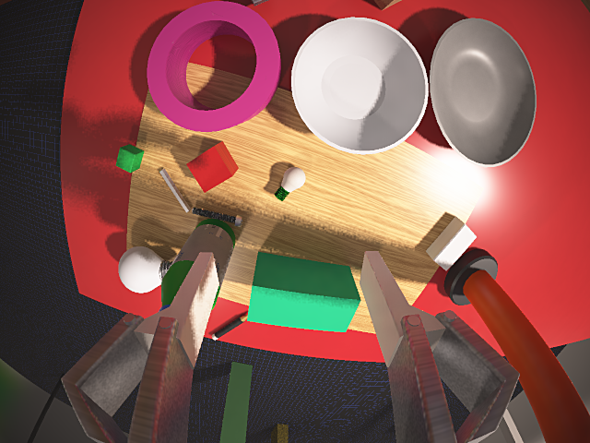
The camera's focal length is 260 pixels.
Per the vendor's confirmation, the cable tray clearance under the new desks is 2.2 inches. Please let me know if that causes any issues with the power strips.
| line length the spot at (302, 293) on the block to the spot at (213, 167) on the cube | 5.7 inches. |
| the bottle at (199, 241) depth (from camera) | 9.1 inches. |
